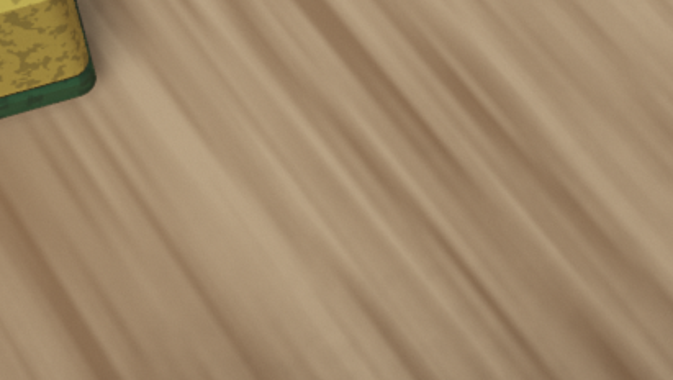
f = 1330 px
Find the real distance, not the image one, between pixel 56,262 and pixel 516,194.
8.1 cm.

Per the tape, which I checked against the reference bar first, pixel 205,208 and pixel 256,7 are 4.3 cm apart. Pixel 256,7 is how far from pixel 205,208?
4.3 cm.

